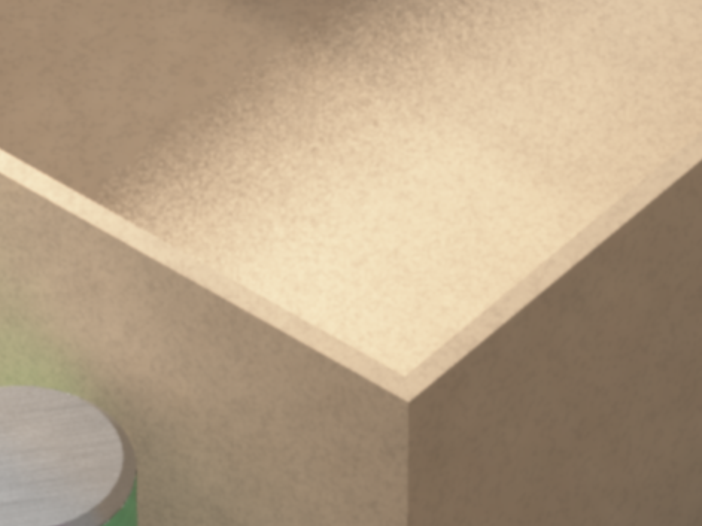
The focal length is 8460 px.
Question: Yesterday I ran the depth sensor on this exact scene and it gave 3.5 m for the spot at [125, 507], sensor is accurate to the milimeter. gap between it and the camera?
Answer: 3.5 m

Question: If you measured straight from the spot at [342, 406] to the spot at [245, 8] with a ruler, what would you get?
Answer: 0.53 m

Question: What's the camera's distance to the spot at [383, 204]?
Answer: 3.84 m

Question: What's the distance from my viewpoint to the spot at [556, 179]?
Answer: 3.85 m

